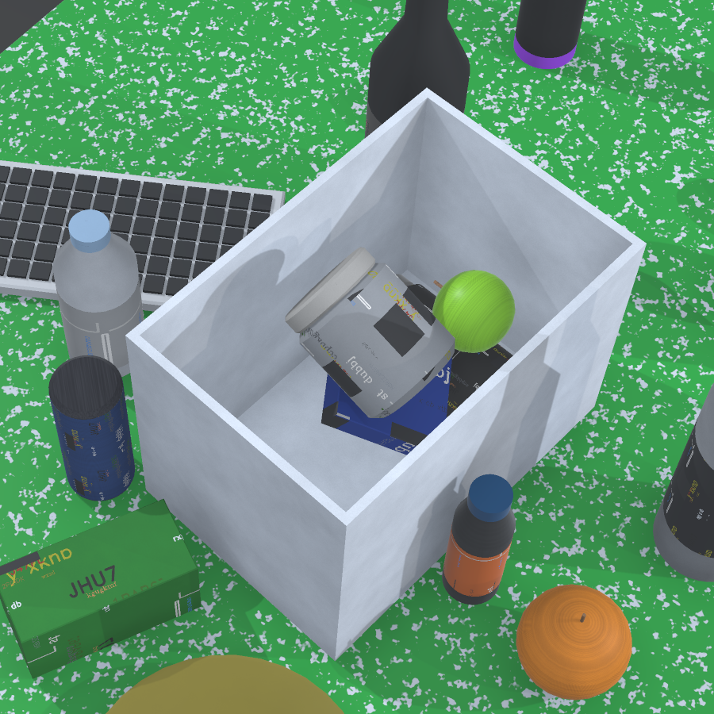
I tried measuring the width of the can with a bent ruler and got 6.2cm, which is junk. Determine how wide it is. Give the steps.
Depth ≈ 122.3 cm
Edges: (58, 435), (128, 421)
Size in pixels = √((128 - 58)² + (435 - 421)²) = 71 px
Focal length ≈ 1690 px
Real size = depth × size in pixels / focal length = 122.3 × 71 / 1690 = 5.1 cm
